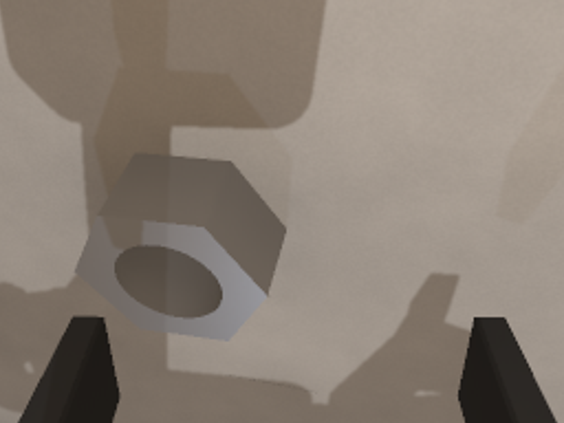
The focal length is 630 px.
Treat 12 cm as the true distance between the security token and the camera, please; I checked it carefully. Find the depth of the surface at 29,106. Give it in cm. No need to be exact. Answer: 14 cm
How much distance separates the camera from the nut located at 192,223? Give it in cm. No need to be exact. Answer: 12 cm
